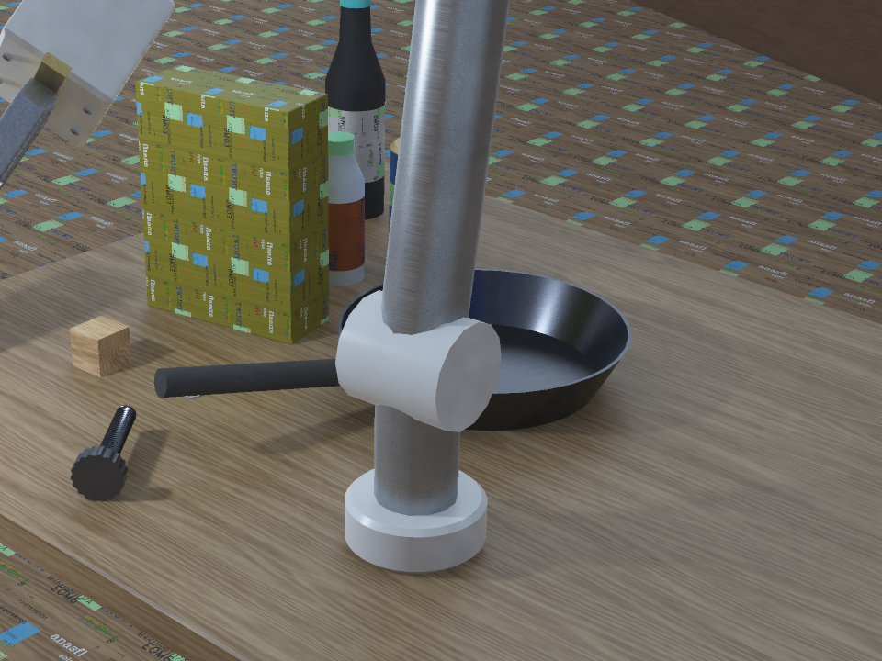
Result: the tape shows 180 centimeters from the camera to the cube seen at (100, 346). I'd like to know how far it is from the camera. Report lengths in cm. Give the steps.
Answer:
Depth ~ 180.0 cm (from the question)
There's nothing to calculate: the depth is 180.0 cm.
